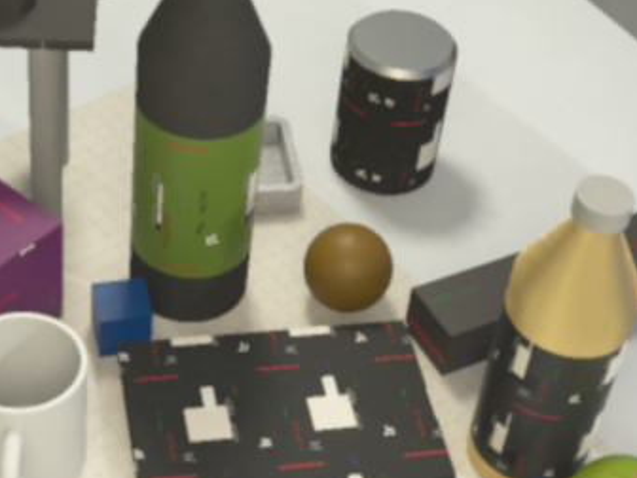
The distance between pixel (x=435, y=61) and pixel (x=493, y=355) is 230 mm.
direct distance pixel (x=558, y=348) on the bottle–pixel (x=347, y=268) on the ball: 177 mm
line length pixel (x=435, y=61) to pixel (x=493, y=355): 230 mm
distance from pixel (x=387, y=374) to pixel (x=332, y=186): 180 mm
